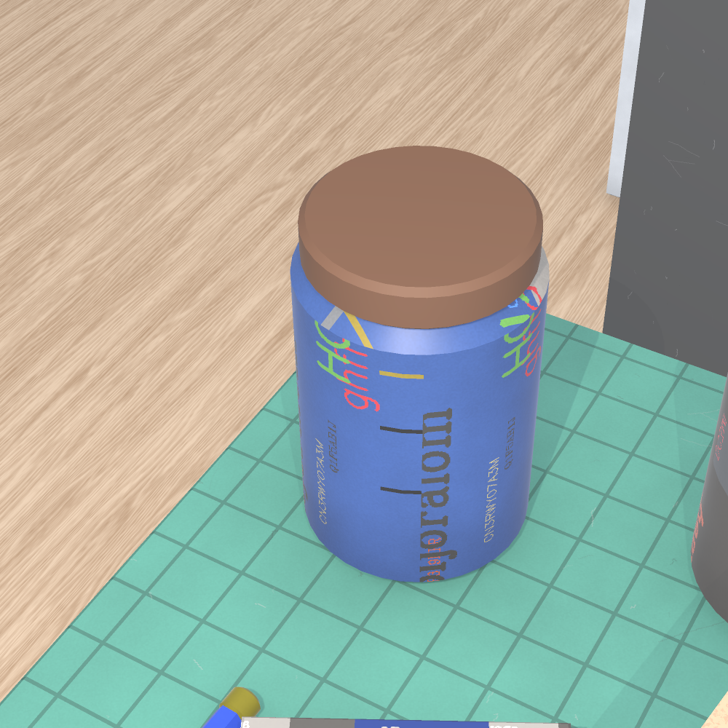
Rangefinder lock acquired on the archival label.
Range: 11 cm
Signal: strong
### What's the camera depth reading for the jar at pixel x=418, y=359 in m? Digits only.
0.41

